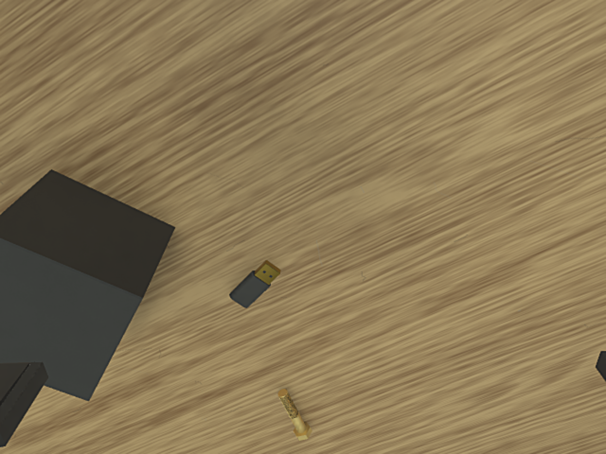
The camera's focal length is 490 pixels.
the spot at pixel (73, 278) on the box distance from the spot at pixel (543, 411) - 0.35 m
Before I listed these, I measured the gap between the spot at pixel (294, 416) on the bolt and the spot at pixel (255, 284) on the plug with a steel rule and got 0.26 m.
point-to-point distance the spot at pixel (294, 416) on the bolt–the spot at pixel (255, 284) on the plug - 0.26 m
